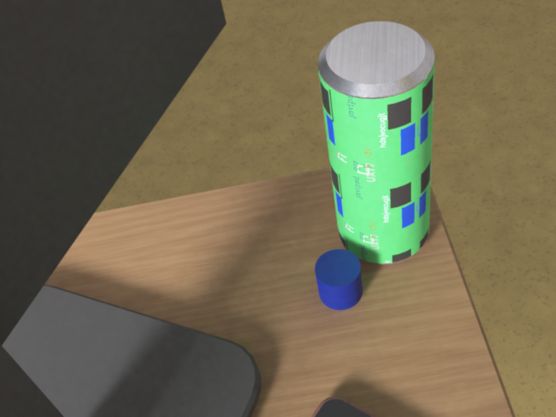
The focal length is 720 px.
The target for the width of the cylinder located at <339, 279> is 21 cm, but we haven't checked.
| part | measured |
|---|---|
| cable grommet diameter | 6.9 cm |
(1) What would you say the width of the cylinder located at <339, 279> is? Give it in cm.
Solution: It's about 2.4 cm across.
